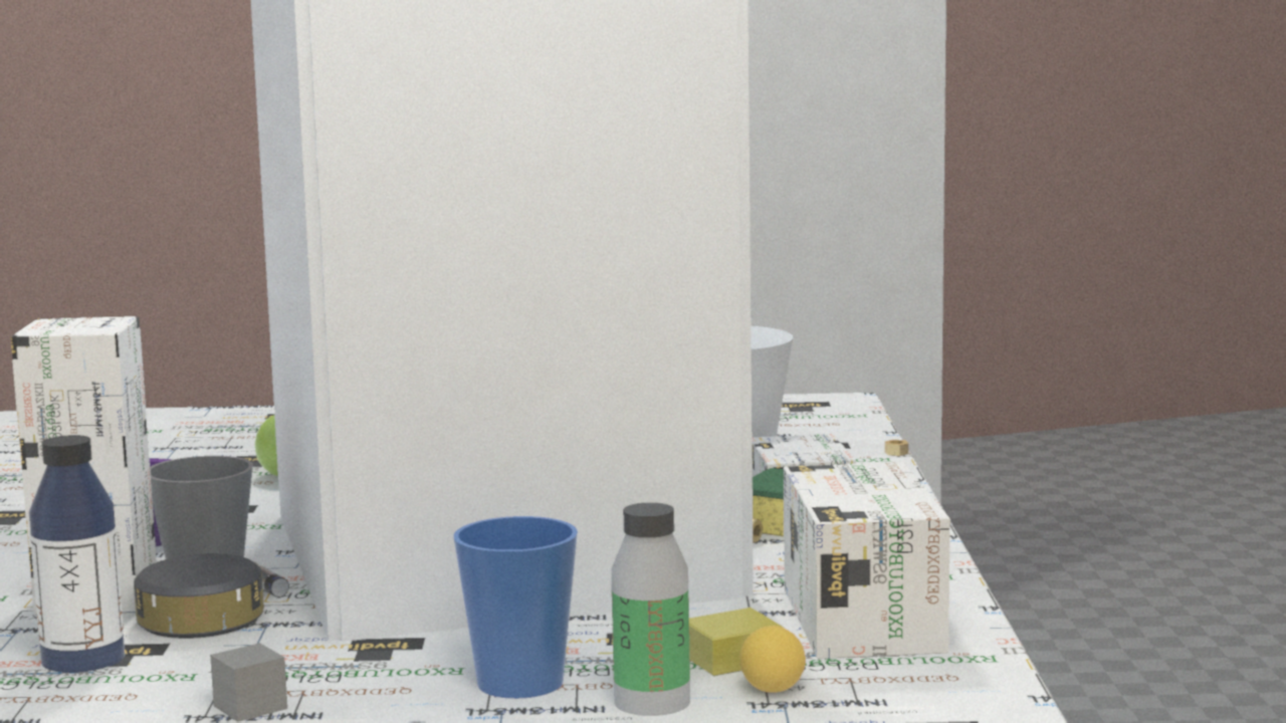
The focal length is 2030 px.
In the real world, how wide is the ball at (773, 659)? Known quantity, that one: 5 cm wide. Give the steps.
Real size ≈ 5.0 cm (given)
Answer: 5.0 cm
